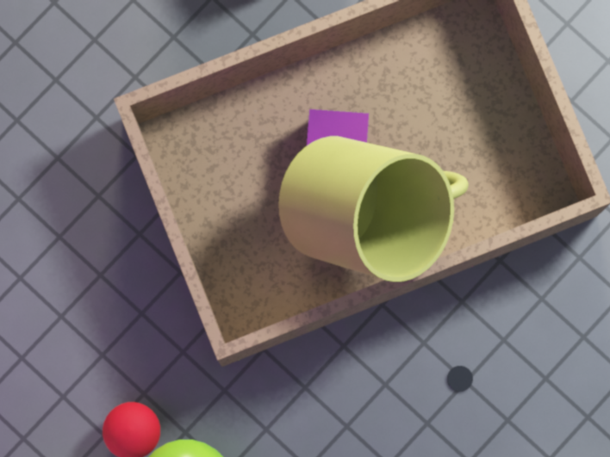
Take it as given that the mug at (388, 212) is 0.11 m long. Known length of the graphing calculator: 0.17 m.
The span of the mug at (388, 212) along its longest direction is 0.11 m.
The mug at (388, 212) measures 0.08 m across.
